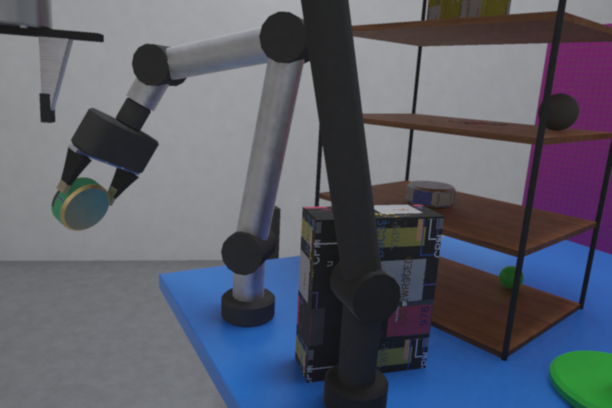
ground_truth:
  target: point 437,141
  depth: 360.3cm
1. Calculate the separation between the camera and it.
360.3cm
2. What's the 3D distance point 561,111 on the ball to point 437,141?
approximately 295cm
